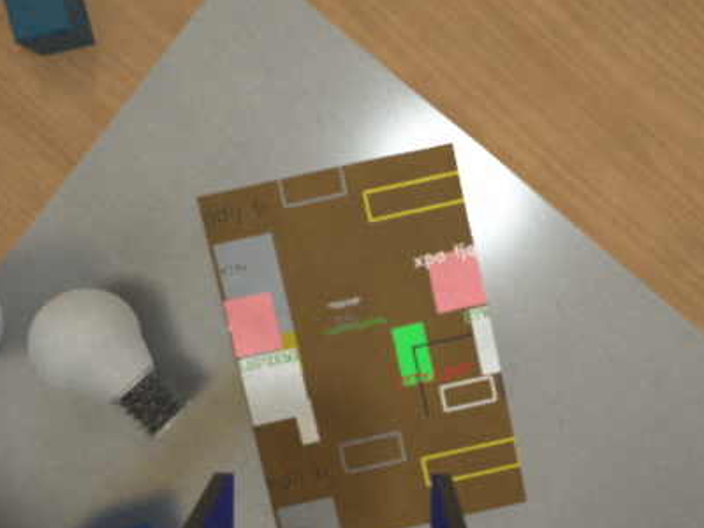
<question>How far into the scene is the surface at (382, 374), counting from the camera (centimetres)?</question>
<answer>approximately 27.8 cm</answer>
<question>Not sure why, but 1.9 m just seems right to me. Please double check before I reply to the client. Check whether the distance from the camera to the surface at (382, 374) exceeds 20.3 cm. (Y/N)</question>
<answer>Y</answer>
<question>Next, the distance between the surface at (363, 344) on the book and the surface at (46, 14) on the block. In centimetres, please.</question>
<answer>approximately 20.3 cm</answer>
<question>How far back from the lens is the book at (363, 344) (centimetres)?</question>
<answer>approximately 27.7 cm</answer>
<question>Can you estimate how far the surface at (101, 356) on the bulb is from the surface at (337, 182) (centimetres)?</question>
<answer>approximately 12.8 cm</answer>
